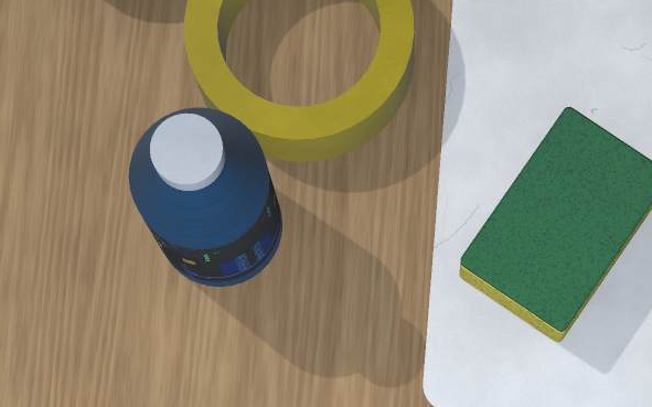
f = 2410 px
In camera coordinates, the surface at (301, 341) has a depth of 114.7 cm.
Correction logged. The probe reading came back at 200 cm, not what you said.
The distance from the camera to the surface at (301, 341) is 200 cm.
